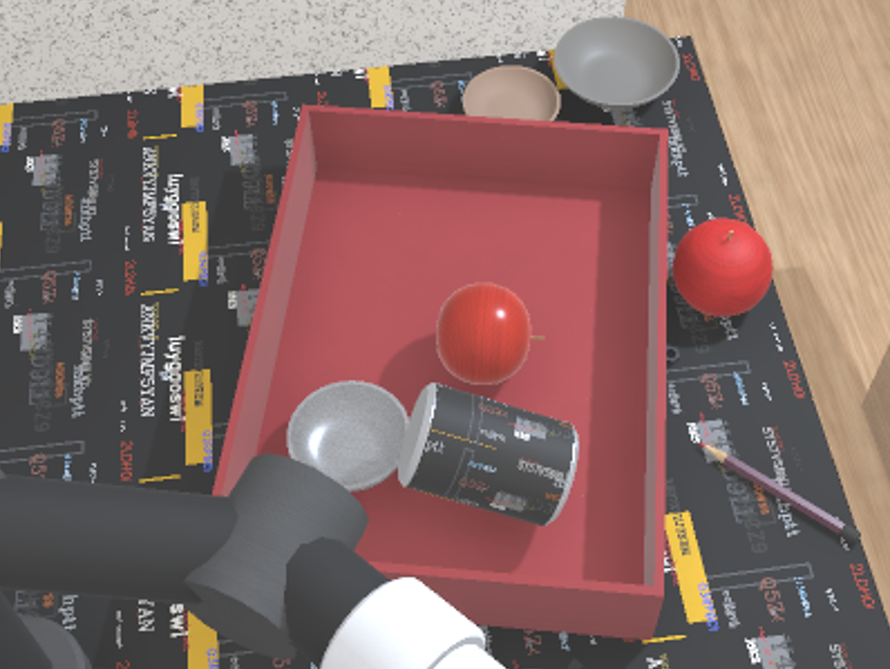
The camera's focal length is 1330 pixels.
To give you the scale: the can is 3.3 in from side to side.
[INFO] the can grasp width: 3.3 in
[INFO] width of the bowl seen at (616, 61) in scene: 5 in
